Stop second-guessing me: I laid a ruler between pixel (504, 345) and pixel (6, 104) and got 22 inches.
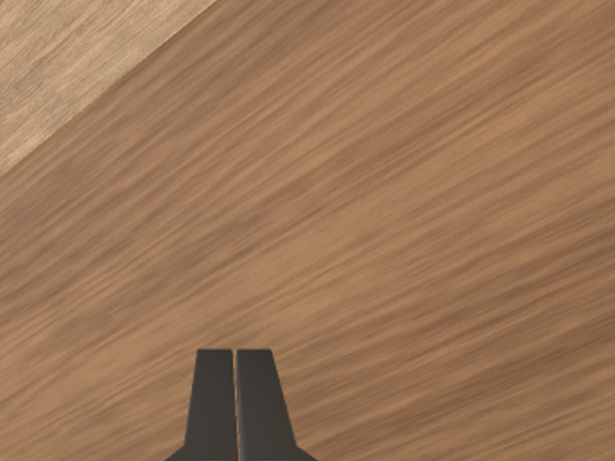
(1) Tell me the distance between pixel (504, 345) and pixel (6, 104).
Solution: 22 inches
